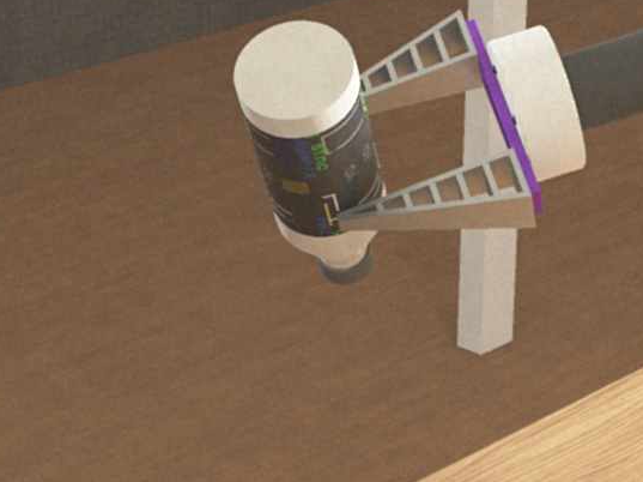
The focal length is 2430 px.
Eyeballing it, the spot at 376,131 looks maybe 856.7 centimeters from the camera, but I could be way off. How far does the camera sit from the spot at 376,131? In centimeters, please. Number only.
436.7

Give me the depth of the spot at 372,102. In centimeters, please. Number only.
127.5

